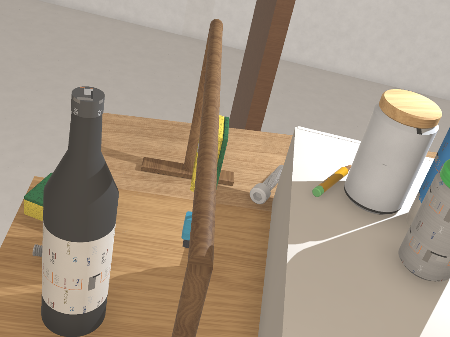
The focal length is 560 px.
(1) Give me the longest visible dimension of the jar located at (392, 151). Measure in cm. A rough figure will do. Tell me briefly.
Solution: 16 centimetres end to end.
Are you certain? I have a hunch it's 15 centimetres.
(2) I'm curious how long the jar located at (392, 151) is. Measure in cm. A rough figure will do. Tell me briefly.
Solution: close to 16 centimetres
